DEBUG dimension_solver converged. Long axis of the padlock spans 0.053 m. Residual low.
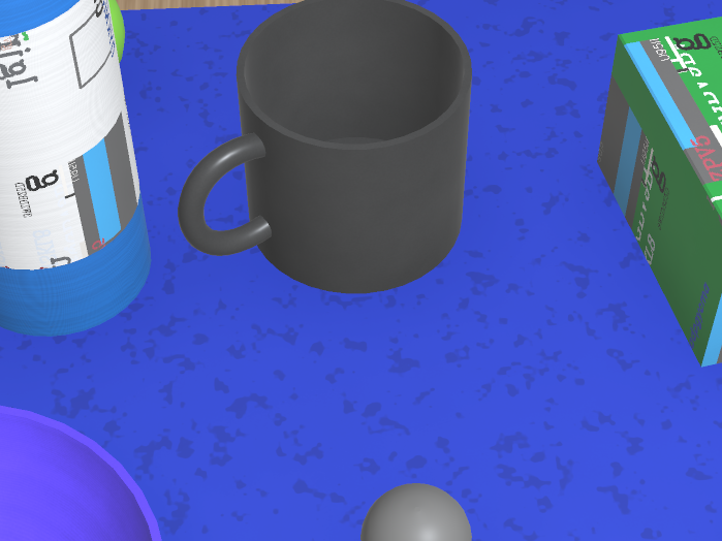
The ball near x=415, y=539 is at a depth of 0.488 m.
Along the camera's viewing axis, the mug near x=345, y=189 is 0.56 m out.
